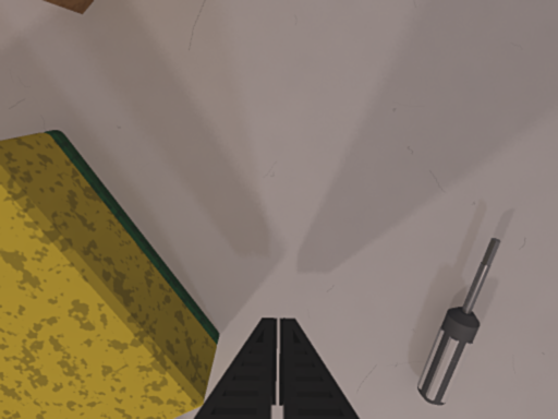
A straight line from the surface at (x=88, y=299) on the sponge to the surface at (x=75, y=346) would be 1.8 cm long.
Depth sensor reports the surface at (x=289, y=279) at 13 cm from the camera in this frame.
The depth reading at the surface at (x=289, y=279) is 13 cm.
